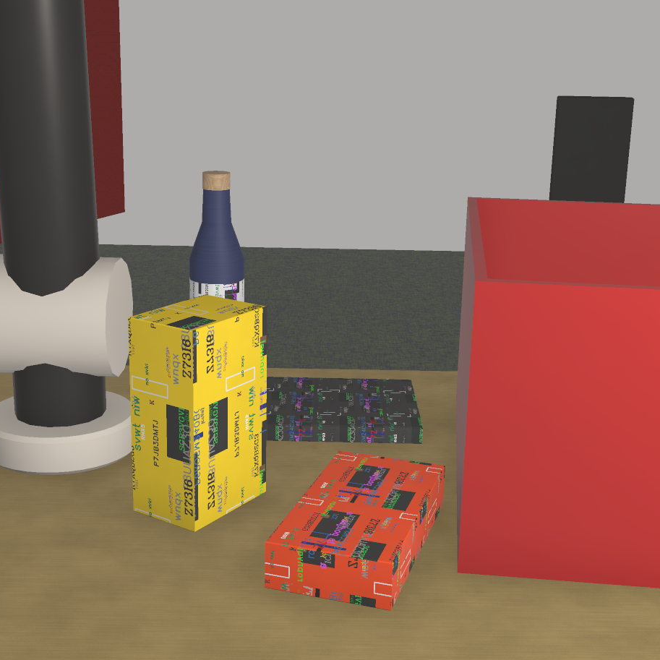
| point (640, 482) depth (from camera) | 75 centimetres |
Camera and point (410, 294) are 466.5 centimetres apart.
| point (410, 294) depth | 466.5 centimetres |
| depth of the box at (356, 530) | 76.7 centimetres |
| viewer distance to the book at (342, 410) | 106 centimetres |
